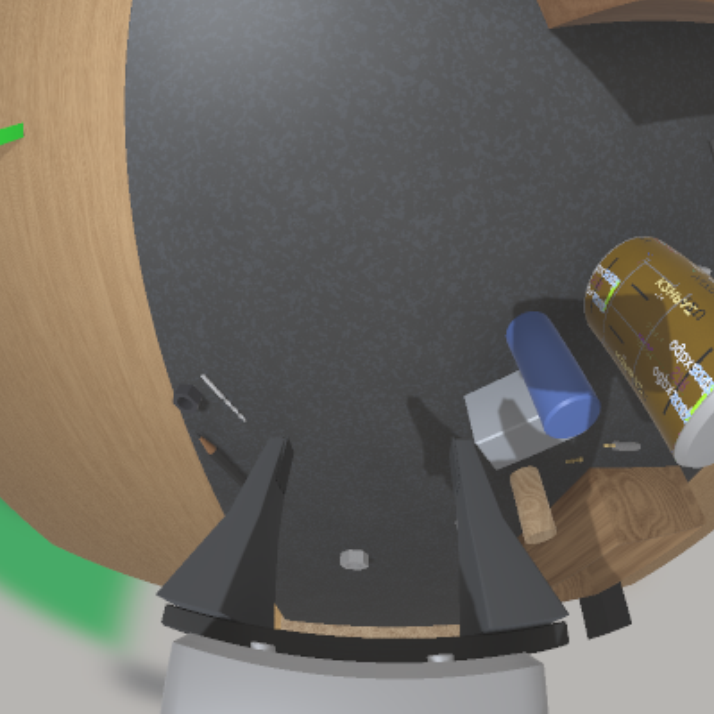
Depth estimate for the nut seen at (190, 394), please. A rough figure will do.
23 cm

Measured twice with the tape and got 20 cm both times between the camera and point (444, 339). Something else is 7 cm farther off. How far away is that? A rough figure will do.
27 cm

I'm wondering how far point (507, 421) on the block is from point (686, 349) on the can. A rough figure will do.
11 cm

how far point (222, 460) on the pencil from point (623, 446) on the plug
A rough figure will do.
35 cm

